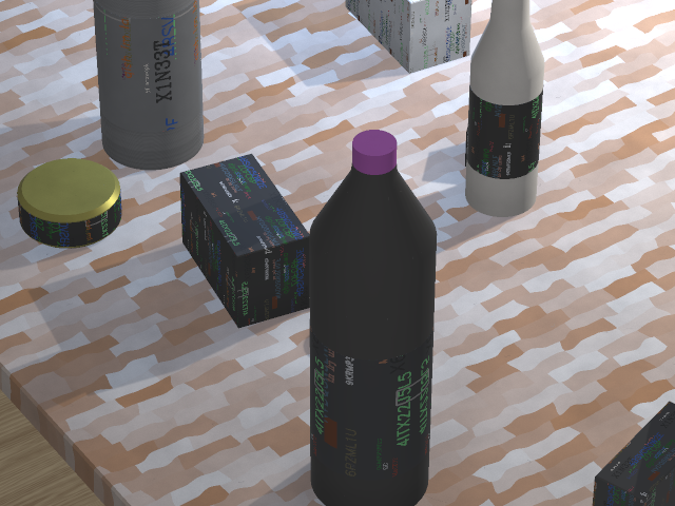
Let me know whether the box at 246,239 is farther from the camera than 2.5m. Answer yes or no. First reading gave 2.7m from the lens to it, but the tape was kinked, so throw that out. no
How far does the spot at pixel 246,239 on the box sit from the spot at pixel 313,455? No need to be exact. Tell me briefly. About 0.2m apart.
